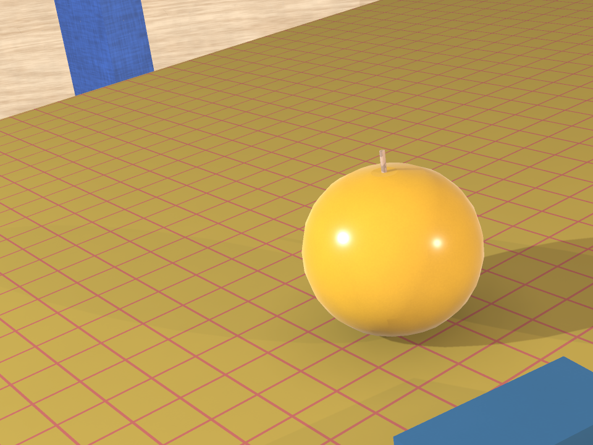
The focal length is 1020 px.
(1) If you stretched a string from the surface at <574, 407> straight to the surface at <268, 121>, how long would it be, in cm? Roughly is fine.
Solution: 48 centimeters.
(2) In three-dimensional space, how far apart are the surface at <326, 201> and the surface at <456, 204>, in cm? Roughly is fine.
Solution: 6 centimeters.
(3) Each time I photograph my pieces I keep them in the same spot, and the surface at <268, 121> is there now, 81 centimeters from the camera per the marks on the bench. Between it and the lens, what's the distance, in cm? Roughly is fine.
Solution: 81 centimeters.
